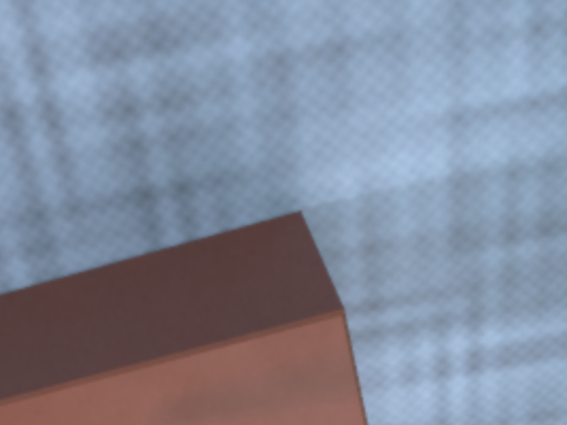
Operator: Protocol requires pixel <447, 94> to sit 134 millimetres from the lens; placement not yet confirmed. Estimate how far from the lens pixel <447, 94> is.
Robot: About 141 millimetres.
